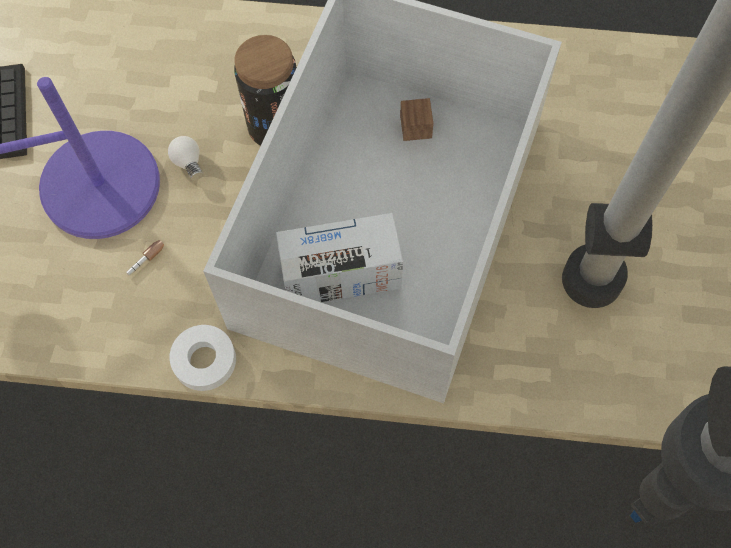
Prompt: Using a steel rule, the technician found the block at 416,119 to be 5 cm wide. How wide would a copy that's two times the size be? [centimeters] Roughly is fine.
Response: 10 cm

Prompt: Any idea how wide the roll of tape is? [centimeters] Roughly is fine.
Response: 9 cm

